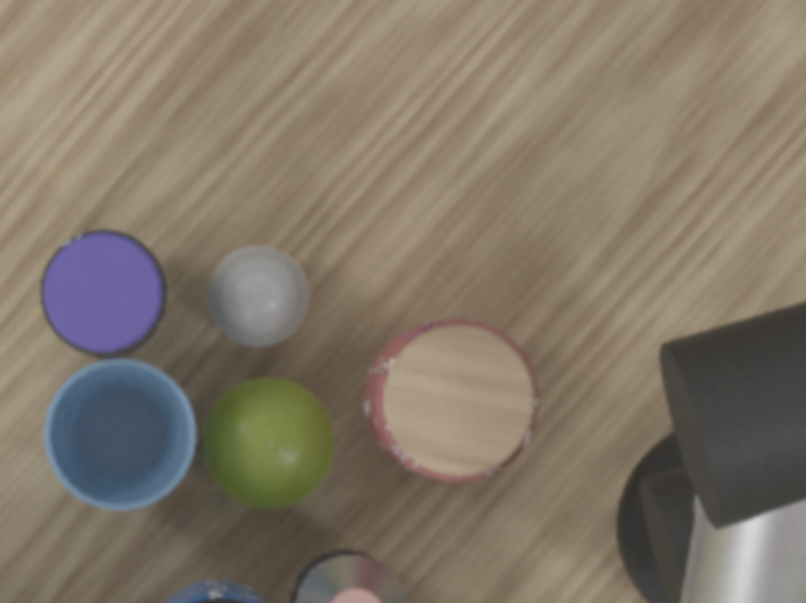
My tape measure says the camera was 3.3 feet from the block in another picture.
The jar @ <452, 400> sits 6.5 feet from the camera.
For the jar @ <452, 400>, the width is 0.3 feet.
